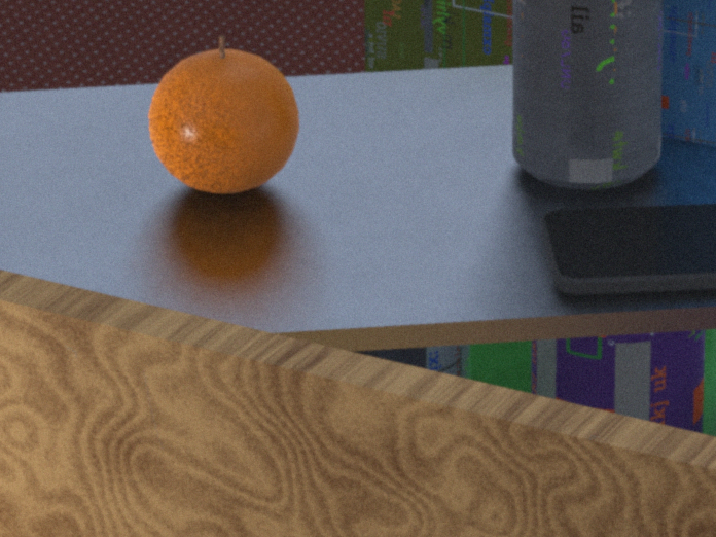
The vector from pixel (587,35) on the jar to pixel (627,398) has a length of 1 foot.
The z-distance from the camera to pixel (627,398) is 7 feet.
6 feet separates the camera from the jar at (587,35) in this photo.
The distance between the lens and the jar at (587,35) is 6 feet.
